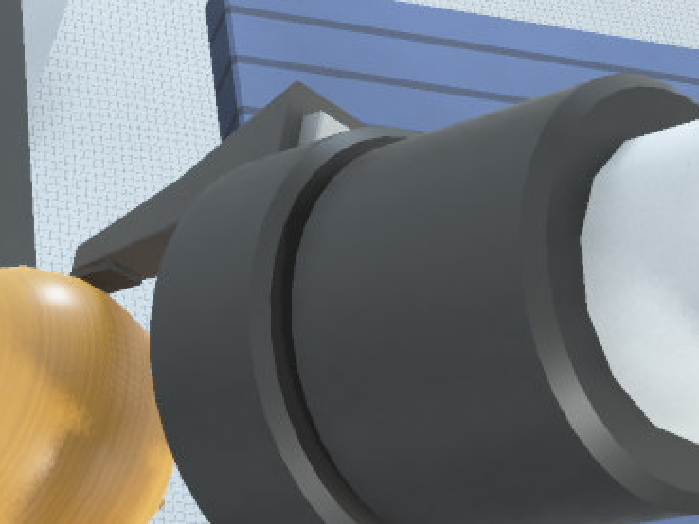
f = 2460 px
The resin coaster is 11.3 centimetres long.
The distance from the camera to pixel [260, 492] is 42.4 centimetres.
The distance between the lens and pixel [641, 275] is 38 centimetres.
